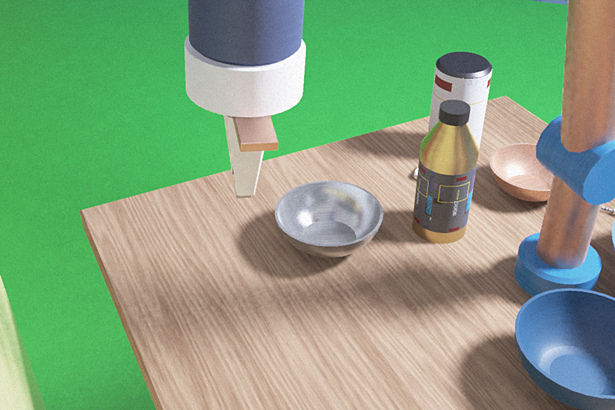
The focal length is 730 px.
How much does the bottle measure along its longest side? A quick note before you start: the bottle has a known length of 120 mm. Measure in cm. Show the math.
Actual size ≈ 12.0 cm (from the question)
There's nothing to calculate: the length is 12.0 cm.
